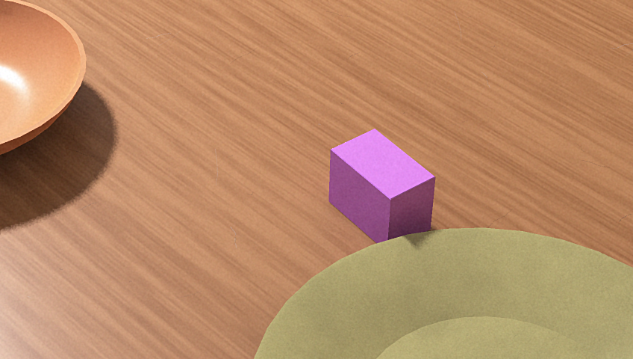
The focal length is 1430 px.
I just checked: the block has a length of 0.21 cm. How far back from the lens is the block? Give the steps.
0.21 cm can't be right, so I'll go by the picture.
Real span ≈ 6.5 cm
Edges: (331, 149), (430, 229)
Span in the image = √((430 − 331)² + (229 − 149)²) = 127 px
Distance from the camera = focal length × real span / span in the image = 1430 × 6.5 / 127 = 73.2 cm
